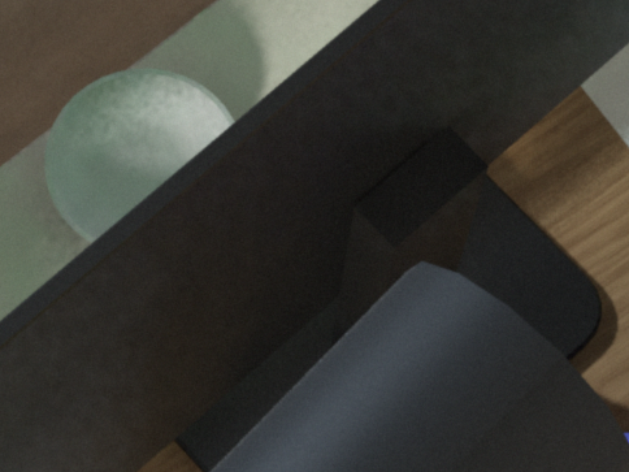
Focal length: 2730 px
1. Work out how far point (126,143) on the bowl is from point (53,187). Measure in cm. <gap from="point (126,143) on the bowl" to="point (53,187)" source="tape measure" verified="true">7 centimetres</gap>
7cm.
